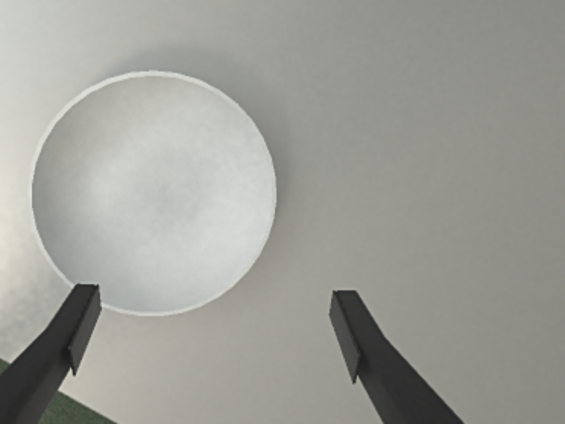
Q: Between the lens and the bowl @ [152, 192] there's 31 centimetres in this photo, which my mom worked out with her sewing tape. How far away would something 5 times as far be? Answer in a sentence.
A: That would be 155 centimetres.
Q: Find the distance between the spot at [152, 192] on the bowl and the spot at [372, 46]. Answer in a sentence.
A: Measured point to point, the spot at [152, 192] on the bowl and the spot at [372, 46] are 18.1 centimetres apart.
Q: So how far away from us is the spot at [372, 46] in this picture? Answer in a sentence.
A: Seen from the camera, the spot at [372, 46] lies at a depth of 34.5 centimetres.
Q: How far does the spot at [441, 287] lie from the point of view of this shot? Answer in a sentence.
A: Measured from the camera, the spot at [441, 287] is 41.4 centimetres away.
